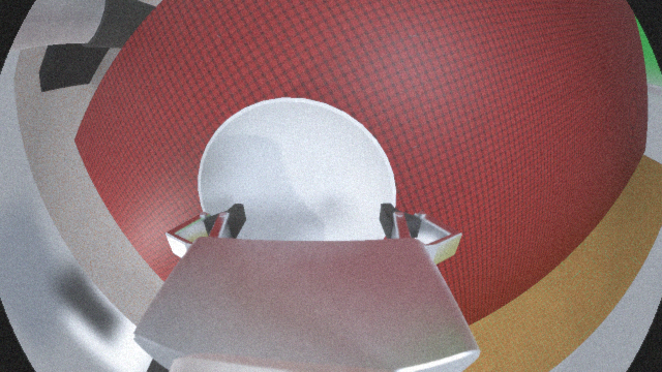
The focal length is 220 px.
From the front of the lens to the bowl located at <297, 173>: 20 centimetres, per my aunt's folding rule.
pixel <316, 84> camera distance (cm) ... 17
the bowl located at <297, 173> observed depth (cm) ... 20
